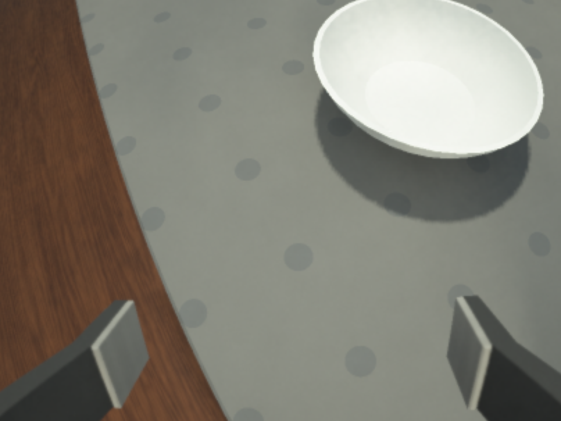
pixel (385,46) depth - 0.237 meters
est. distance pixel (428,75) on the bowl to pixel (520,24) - 0.12 meters
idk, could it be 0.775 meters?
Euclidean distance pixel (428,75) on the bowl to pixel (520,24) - 0.12 meters
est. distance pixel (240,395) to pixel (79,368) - 0.1 meters
